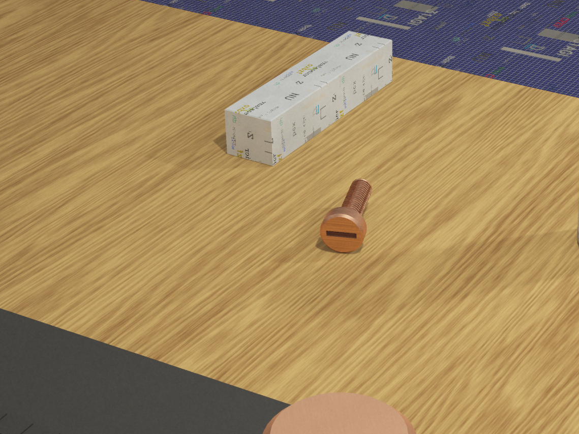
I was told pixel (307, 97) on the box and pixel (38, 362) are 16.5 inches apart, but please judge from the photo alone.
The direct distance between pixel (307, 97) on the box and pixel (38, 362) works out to 13.9 inches.
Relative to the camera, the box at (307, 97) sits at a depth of 43.5 inches.
